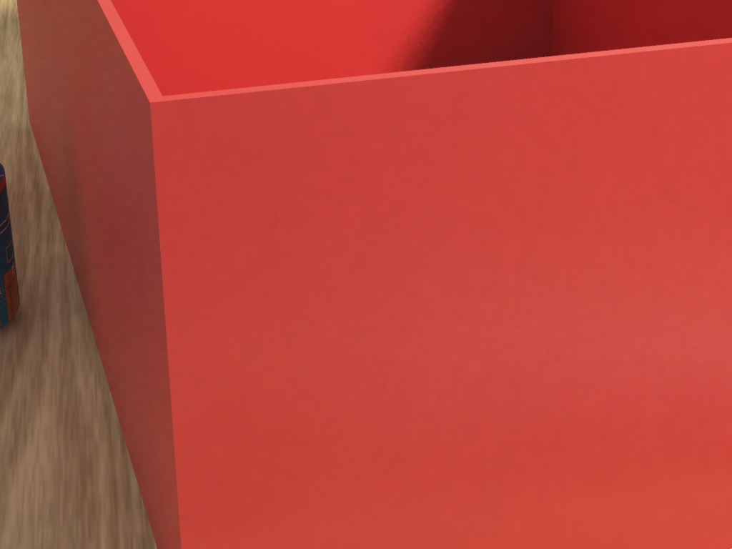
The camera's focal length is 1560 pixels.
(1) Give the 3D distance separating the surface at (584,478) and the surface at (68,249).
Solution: 409 mm.
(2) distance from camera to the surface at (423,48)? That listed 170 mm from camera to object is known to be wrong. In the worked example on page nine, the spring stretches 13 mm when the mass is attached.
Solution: 1166 mm.
